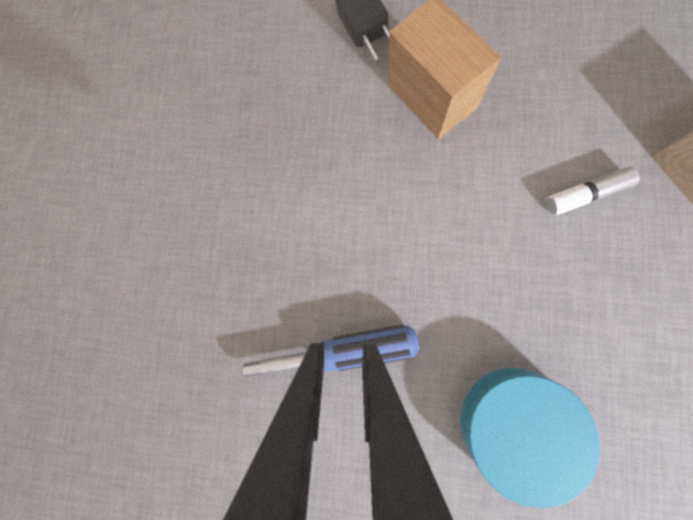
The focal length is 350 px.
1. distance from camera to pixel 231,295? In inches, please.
8.1 inches
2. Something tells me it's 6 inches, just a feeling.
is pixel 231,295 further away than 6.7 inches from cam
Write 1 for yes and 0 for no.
1
